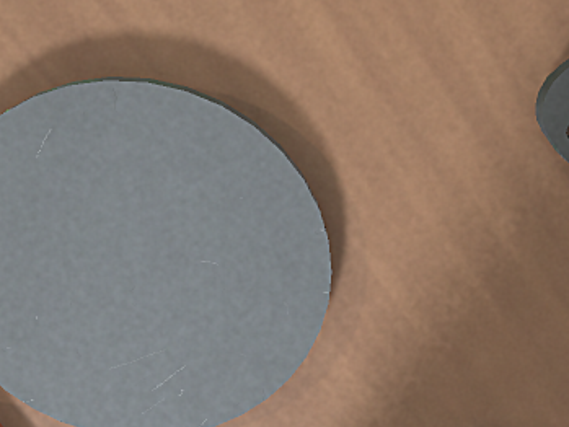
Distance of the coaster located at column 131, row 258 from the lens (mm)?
Depth: 147 millimetres.
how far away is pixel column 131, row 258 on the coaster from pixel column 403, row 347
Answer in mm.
approx 66 millimetres
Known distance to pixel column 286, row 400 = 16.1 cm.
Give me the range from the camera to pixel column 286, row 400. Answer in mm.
Using the given value, 161 millimetres.
